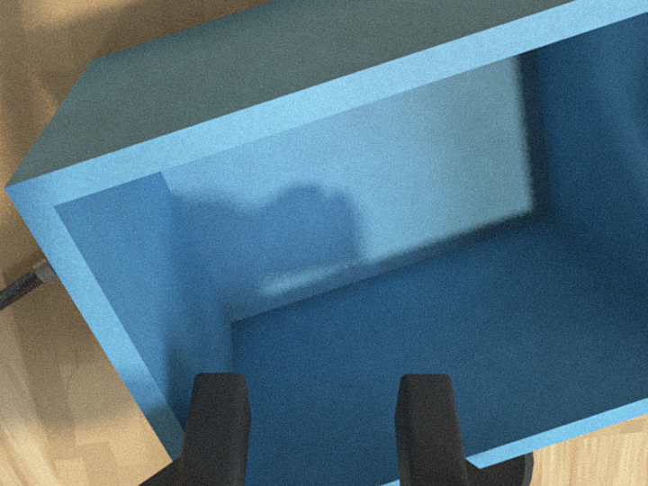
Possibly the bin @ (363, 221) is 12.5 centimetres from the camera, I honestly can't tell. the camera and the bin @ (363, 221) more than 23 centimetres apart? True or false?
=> false
